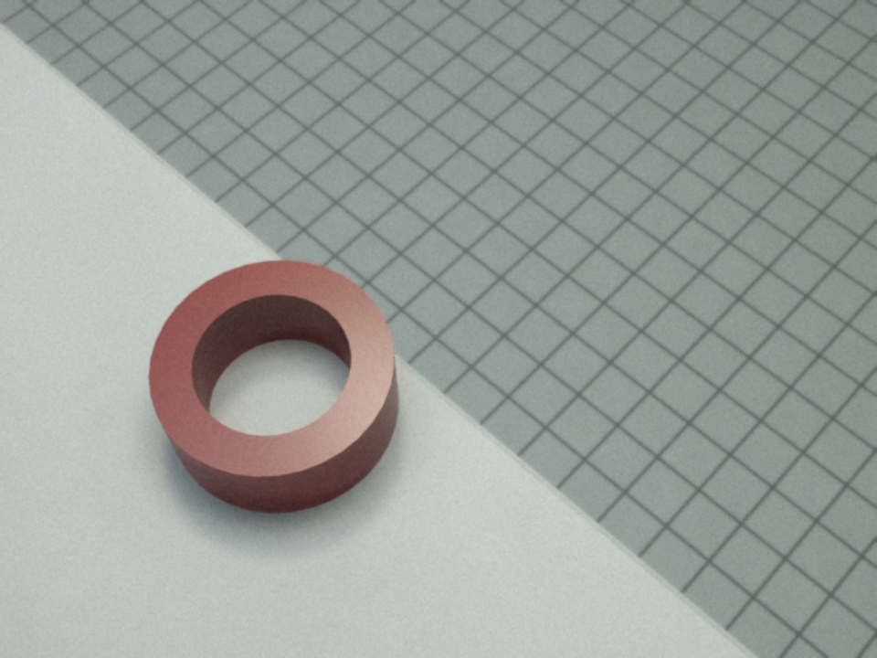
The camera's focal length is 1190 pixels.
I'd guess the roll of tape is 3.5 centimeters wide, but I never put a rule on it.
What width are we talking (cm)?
About 4.8 centimeters.

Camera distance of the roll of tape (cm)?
Somewhere near 25.3 centimeters.

